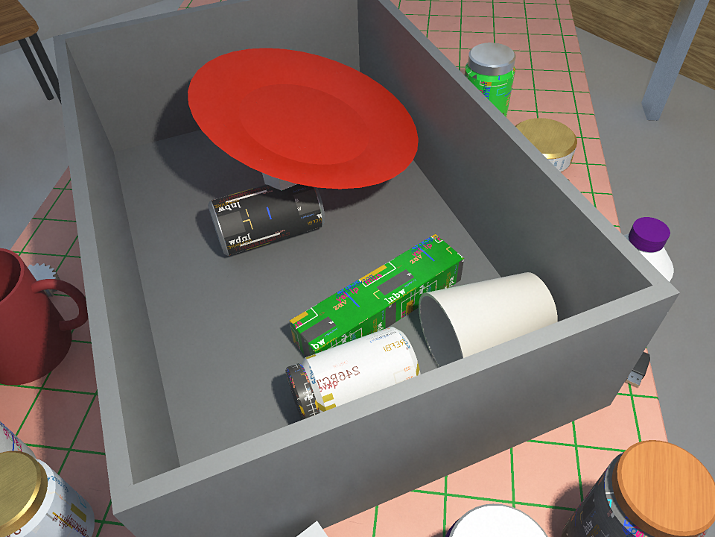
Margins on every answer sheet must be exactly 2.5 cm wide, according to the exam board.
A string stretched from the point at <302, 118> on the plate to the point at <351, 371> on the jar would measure 31.8 cm.
